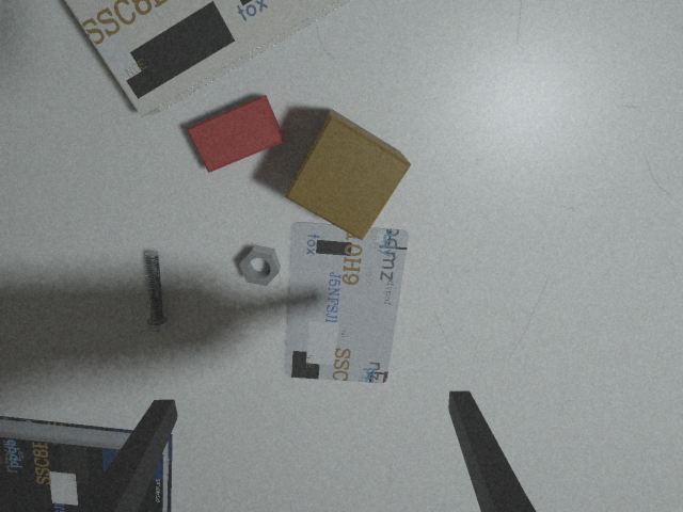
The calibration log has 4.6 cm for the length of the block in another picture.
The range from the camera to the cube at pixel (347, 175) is 16.7 cm.
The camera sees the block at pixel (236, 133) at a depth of 18.3 cm.
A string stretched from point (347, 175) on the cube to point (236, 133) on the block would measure 5.1 cm.
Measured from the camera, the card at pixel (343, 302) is 22.4 cm away.
